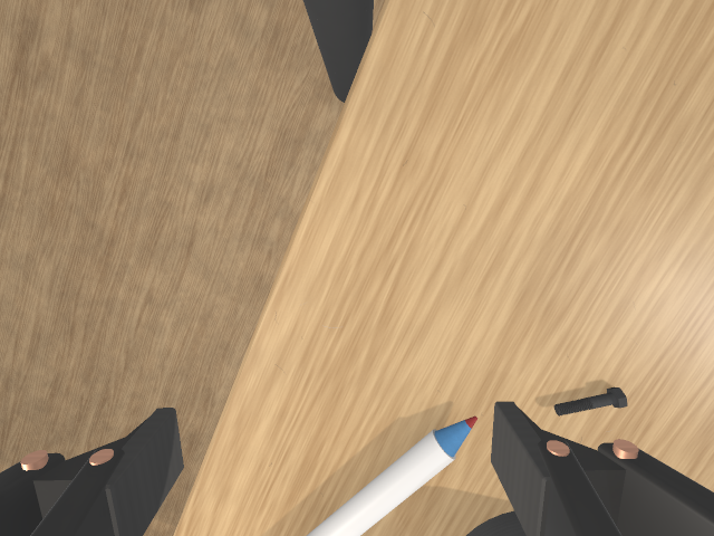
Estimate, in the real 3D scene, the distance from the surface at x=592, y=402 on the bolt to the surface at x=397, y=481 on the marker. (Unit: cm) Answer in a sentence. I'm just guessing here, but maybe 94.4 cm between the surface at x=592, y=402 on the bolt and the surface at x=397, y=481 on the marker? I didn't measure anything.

The straight-line distance between the surface at x=592, y=402 on the bolt and the surface at x=397, y=481 on the marker is 10.8 cm.

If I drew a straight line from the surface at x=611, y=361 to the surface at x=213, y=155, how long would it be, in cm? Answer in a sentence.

The Euclidean distance from the surface at x=611, y=361 to the surface at x=213, y=155 measures 96 cm.

